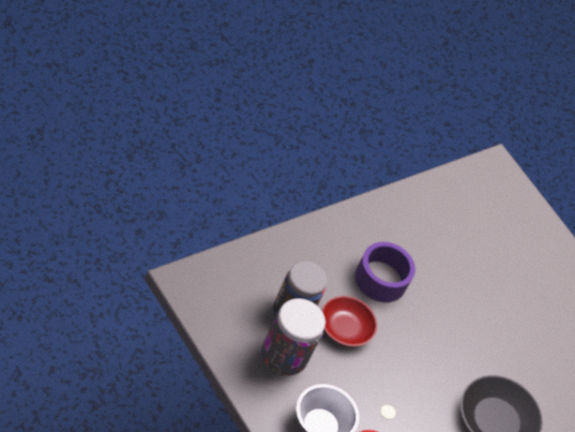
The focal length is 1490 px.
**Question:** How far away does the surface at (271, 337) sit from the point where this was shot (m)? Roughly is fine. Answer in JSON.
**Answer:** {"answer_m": 2.3}

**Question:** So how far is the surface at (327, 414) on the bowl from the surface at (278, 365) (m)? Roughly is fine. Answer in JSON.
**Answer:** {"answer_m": 0.1}

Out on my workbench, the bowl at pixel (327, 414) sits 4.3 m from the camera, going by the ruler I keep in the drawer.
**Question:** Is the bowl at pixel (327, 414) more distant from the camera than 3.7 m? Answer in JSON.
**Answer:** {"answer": true}

